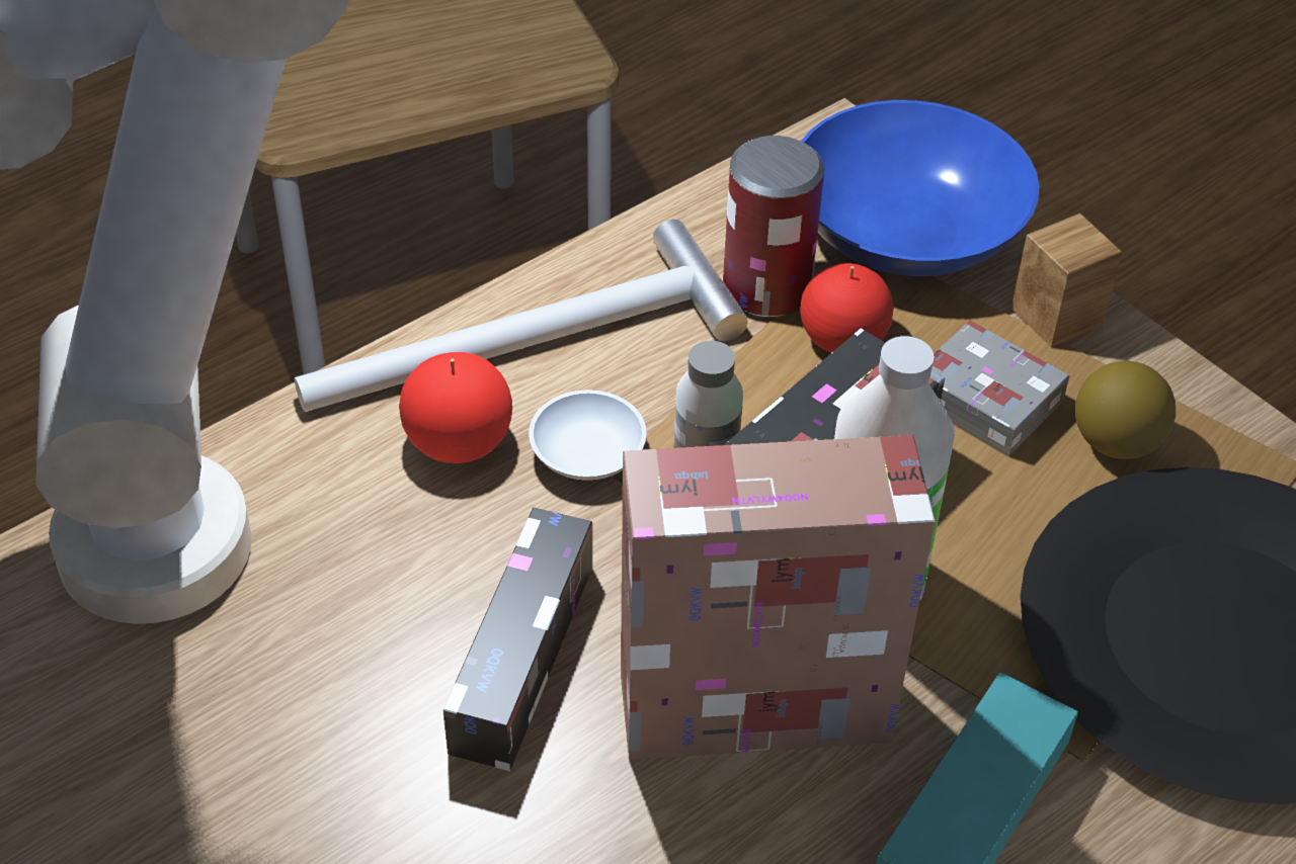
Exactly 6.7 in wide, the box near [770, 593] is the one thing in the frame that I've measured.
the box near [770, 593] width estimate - 6.7 in.
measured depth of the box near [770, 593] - 43.2 in.
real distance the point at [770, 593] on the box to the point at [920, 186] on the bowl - 22.8 in.
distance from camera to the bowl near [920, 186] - 62.1 in.
